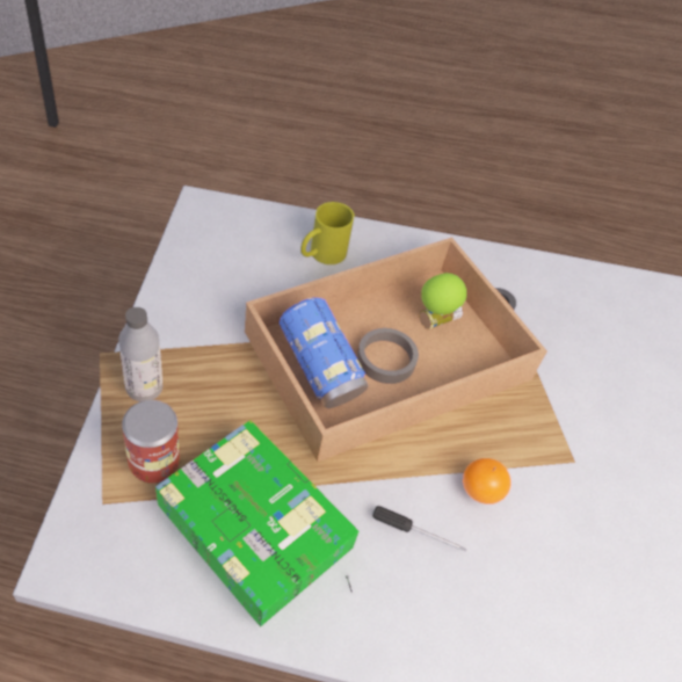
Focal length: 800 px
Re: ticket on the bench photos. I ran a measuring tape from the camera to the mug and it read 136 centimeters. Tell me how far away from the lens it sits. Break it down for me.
Distance from the camera = 136.0 cm (from the question)
There's nothing to calculate: the depth is 136.0 cm.
